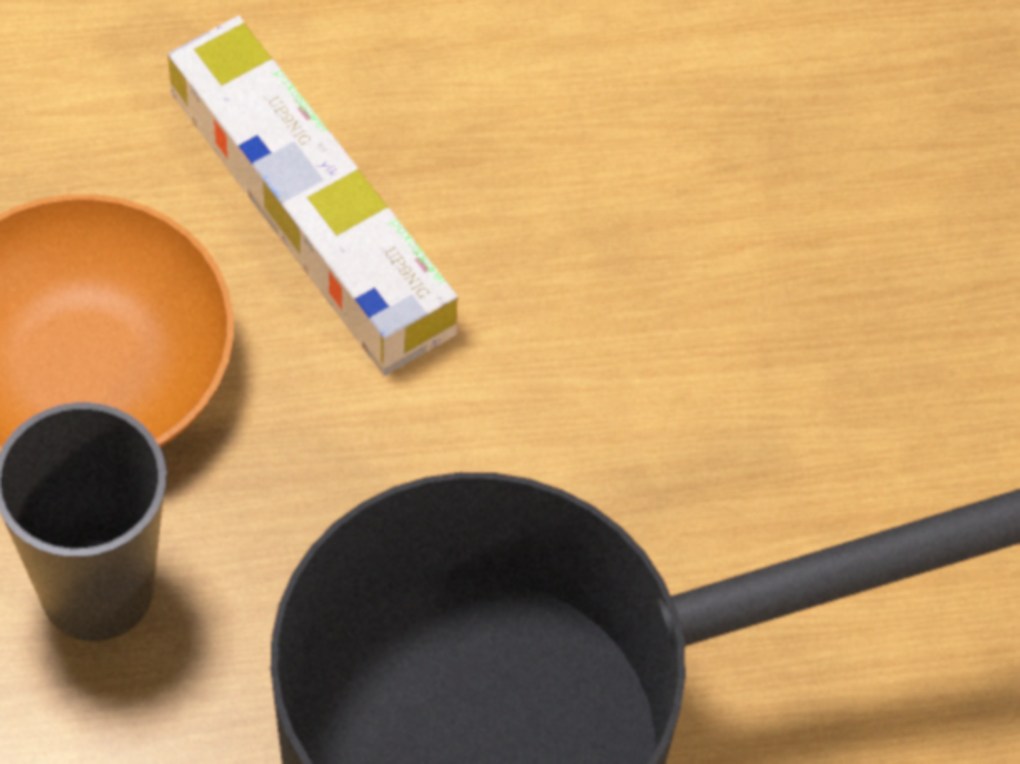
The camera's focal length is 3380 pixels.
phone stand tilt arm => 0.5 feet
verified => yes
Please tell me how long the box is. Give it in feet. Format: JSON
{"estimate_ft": 0.6}
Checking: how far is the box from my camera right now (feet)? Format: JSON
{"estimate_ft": 5.1}
